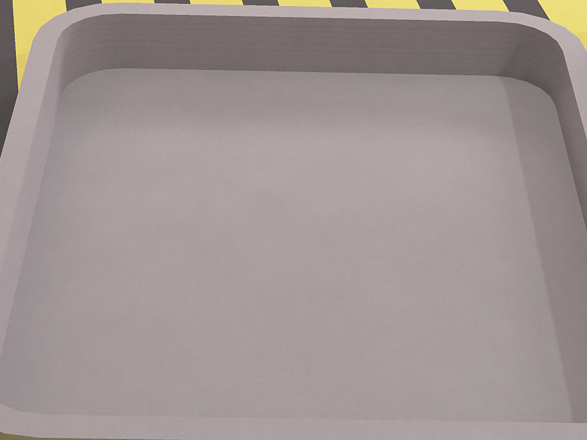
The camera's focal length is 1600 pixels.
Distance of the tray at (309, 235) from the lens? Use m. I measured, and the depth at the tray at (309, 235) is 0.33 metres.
0.33
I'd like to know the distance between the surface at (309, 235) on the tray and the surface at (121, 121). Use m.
0.06
